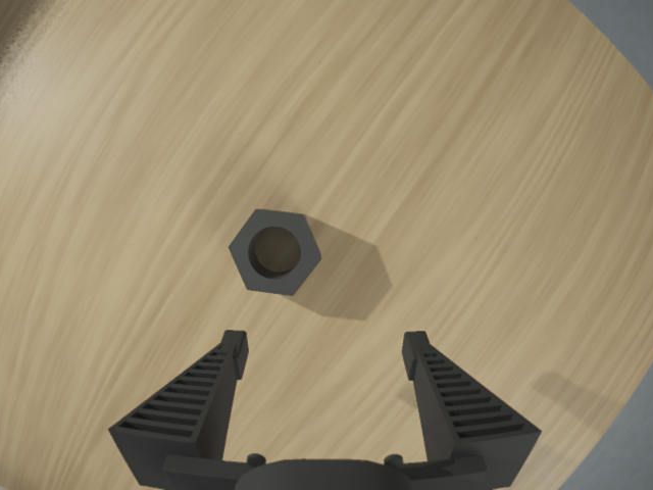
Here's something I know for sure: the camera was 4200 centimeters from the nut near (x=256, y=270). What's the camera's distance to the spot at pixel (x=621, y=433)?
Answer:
125.3 centimeters
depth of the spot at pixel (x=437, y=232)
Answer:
20.2 centimeters
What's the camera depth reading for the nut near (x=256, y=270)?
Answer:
Roughly 18.4 centimeters. The 4200 centimeters figure must have the wrong number or unit.
